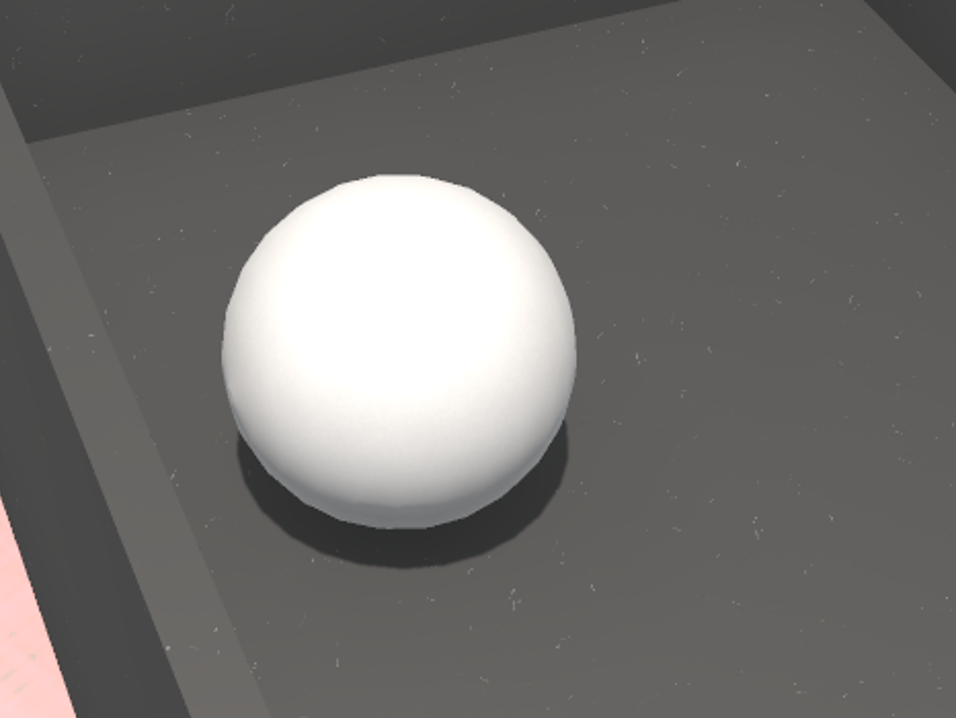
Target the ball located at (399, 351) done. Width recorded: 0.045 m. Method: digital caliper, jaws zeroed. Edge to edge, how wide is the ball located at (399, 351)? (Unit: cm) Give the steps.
True size = 4.5 cm (your figure)
Answer: 4.5 cm
